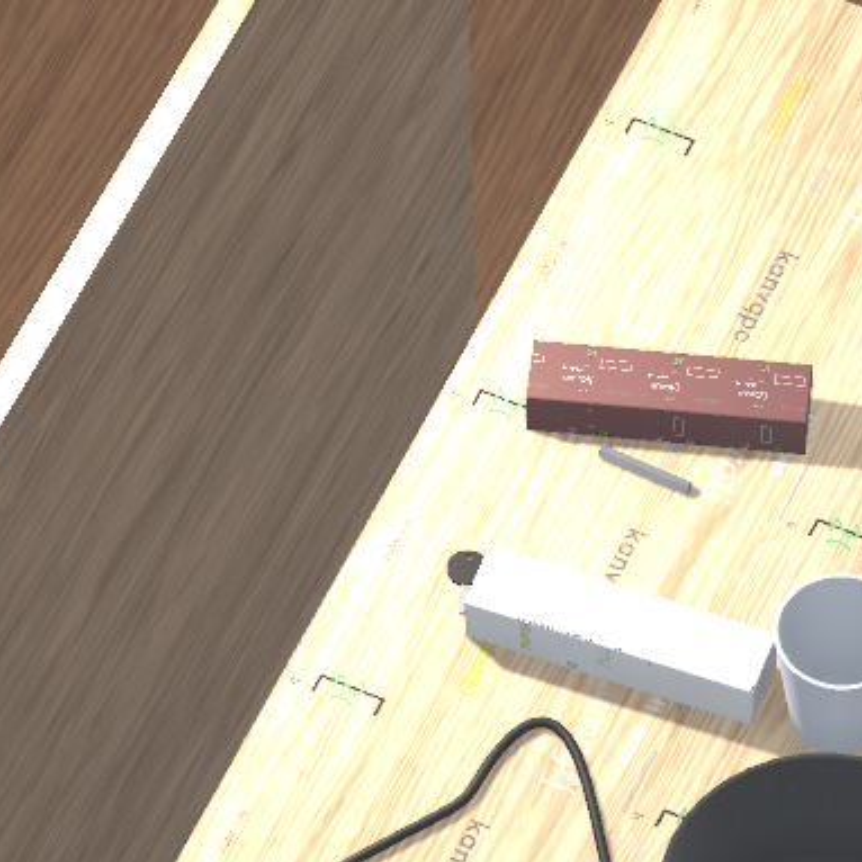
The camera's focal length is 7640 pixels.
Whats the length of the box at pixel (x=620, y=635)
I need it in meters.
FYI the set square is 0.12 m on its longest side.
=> about 0.19 m
